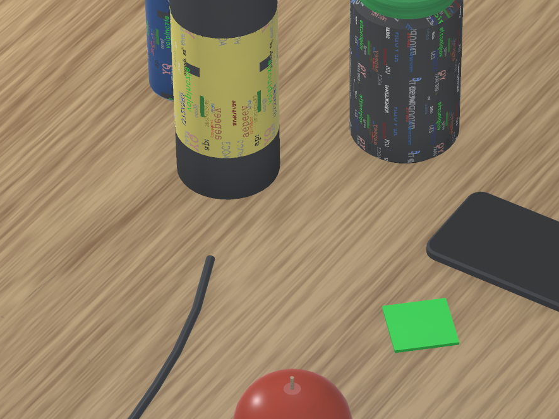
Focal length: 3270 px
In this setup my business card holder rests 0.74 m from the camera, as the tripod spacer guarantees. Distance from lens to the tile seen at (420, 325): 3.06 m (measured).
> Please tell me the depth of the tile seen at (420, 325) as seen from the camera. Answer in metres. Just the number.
3.06
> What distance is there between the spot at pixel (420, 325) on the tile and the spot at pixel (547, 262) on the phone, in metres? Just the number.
0.15
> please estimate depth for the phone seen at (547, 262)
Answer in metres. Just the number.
3.11
